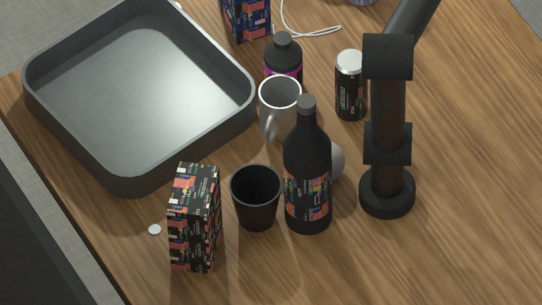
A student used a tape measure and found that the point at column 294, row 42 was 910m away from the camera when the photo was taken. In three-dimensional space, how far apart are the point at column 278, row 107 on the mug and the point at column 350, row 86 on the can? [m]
Around 0.15m, point to point.
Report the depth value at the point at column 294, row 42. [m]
910m can't be right. It looks like about 5.15m.
